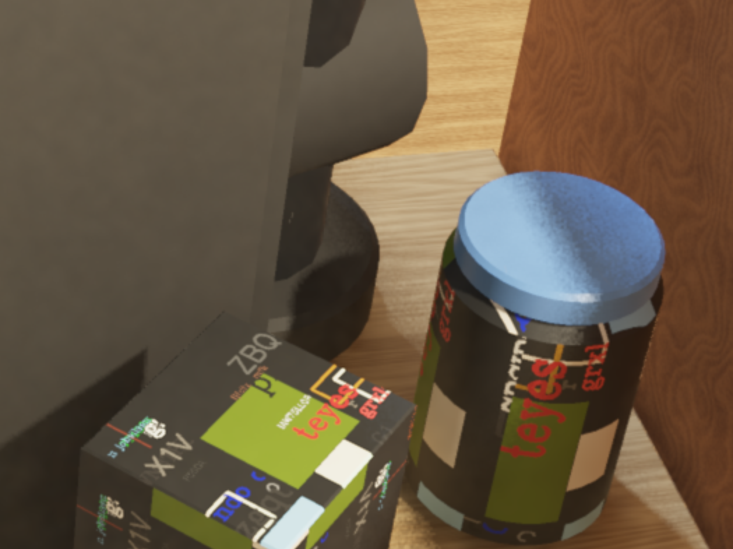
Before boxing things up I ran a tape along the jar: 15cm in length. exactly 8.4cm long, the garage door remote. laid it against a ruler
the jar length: 15cm.
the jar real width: 8cm.
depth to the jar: 84cm.
